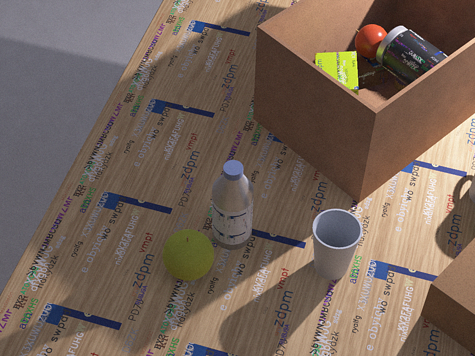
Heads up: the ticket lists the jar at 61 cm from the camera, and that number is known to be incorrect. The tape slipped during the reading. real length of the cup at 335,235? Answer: 11 cm
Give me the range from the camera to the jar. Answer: 154 cm
